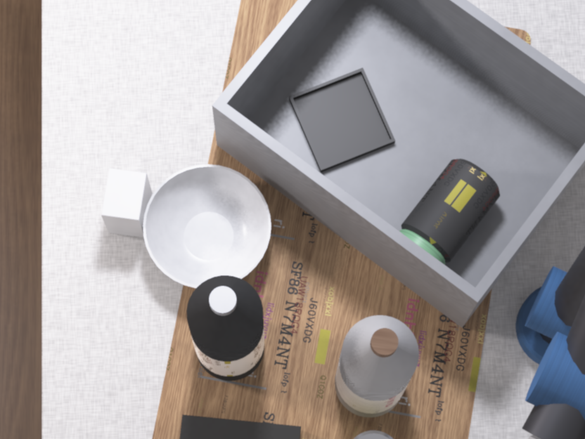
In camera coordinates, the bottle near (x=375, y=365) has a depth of 6.1 feet.
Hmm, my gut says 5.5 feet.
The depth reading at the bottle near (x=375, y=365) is 6.1 feet.
